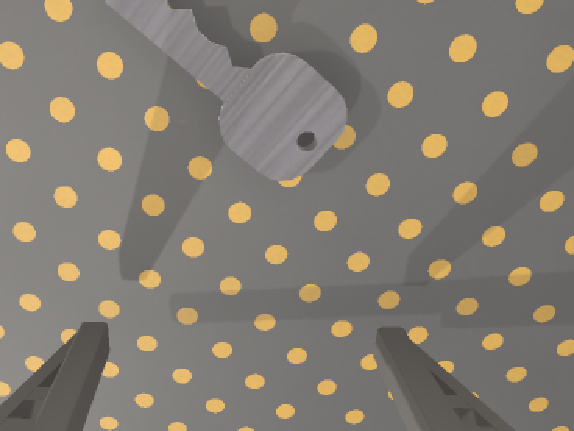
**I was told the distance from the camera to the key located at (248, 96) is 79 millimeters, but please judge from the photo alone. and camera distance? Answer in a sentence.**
It's 81 millimeters away.

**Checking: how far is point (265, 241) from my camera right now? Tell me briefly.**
98 millimeters from the camera.

